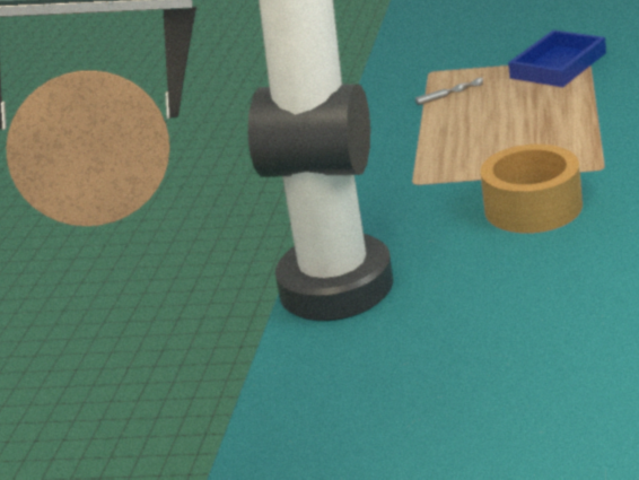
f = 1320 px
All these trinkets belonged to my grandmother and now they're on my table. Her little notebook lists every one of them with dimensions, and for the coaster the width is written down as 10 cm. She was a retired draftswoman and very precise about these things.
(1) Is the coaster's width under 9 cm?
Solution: no
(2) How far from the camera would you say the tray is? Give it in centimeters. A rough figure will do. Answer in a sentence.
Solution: The distance from the camera to the tray is 193 cm.
